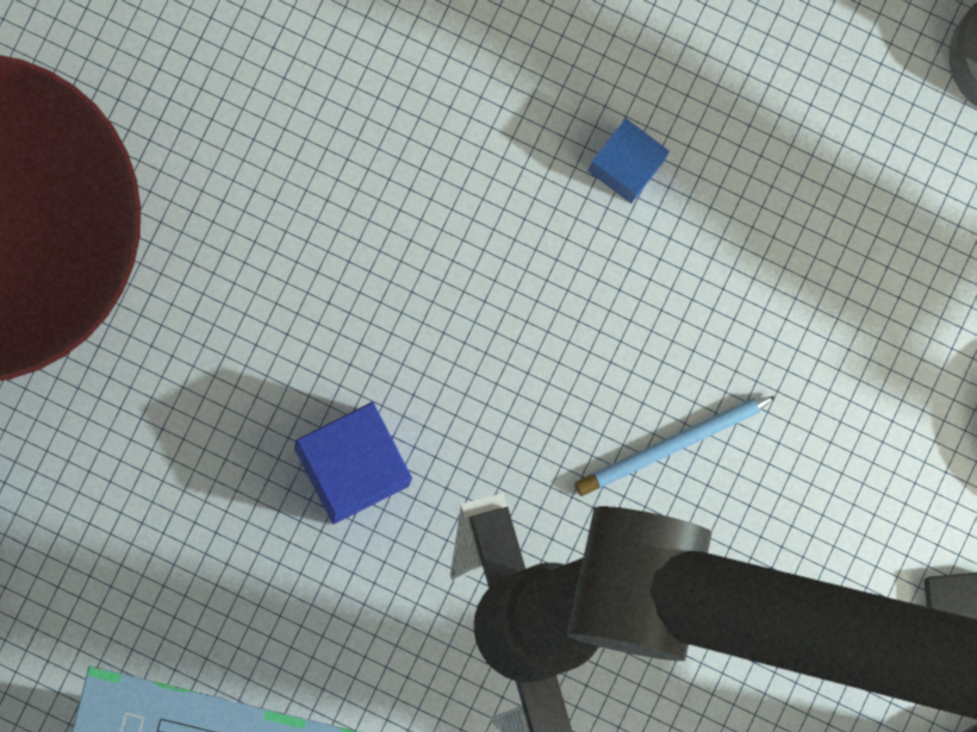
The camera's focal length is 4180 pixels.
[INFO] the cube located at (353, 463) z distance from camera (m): 2.43
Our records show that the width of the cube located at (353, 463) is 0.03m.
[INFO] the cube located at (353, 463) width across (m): 0.03
